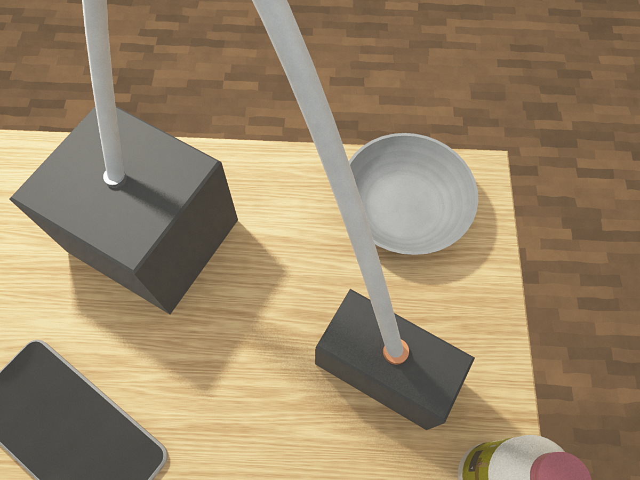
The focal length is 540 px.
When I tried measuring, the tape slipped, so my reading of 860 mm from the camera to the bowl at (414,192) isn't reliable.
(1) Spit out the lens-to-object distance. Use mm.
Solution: 524
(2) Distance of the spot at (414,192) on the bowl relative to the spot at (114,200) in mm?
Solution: 275
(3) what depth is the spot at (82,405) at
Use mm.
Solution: 437
